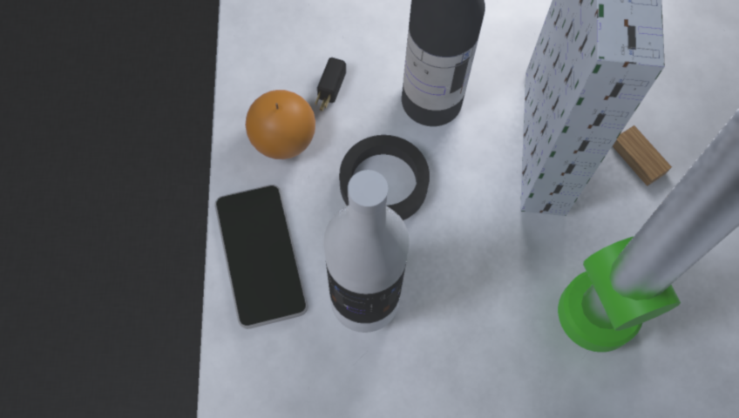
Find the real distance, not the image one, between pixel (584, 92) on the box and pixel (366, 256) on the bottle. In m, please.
Around 0.231 meters

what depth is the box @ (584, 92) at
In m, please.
Around 0.654 meters

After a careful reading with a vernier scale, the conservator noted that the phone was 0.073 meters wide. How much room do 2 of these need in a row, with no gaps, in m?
0.146 meters

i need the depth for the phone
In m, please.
Around 0.827 meters

